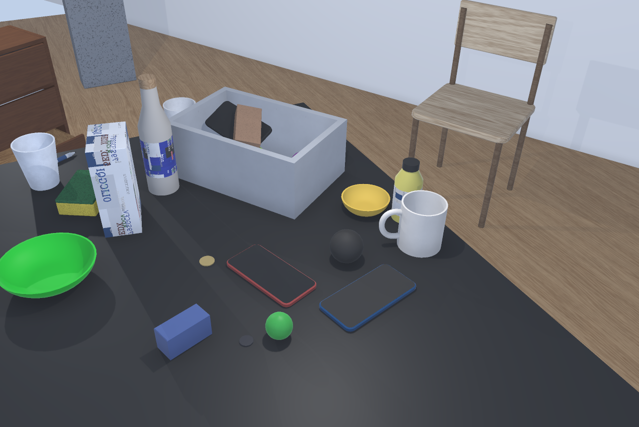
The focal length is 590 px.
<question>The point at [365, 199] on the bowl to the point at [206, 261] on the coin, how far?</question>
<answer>0.335 m</answer>
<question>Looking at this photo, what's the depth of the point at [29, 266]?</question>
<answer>0.966 m</answer>
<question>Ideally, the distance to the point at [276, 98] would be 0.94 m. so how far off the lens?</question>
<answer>3.765 m</answer>
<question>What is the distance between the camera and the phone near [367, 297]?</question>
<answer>0.921 m</answer>
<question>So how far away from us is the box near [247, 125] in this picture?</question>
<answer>1.144 m</answer>
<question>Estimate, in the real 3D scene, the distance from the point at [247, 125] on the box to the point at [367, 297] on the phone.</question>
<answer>0.43 m</answer>
